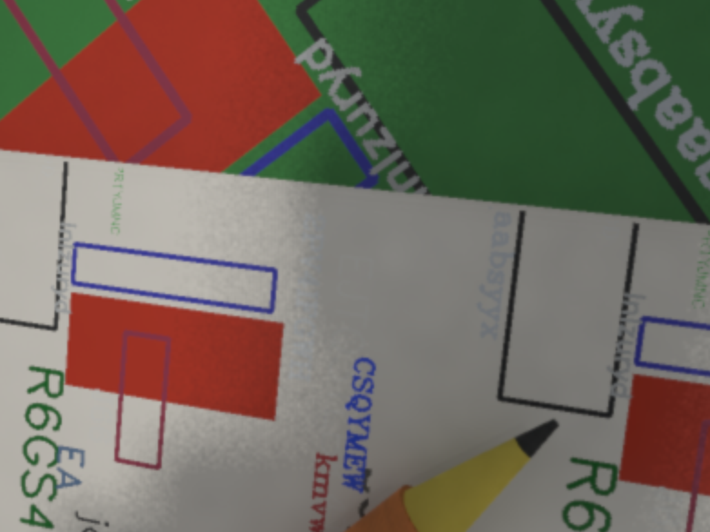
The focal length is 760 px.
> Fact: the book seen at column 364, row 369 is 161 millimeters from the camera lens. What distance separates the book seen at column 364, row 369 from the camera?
161 millimeters.
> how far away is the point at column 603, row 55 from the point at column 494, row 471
Approximately 88 millimeters.
